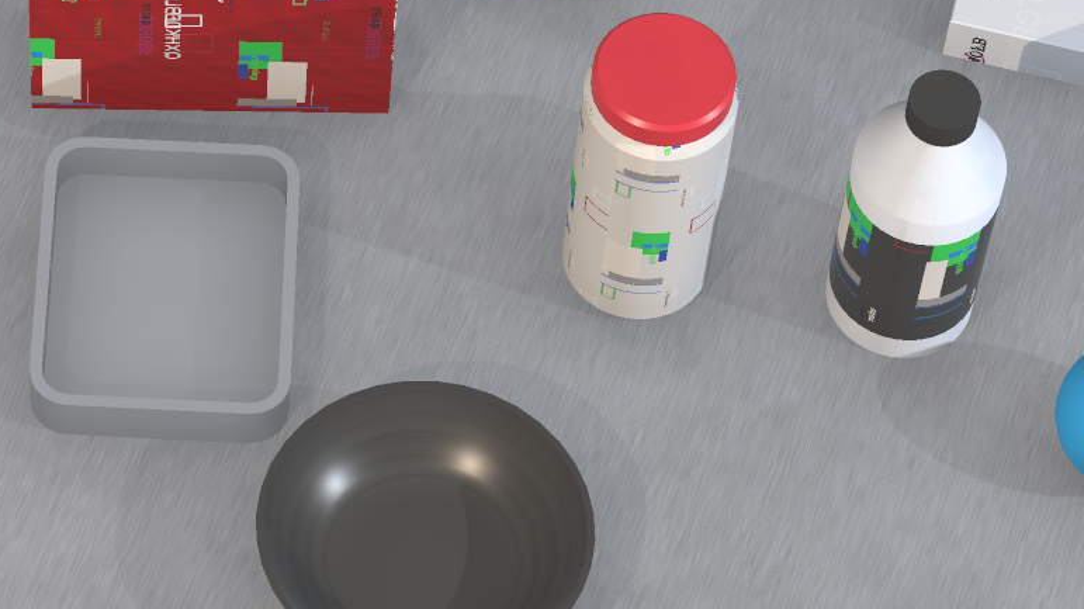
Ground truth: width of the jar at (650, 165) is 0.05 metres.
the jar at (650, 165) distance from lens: 1.73 metres
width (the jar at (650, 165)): 0.05 metres
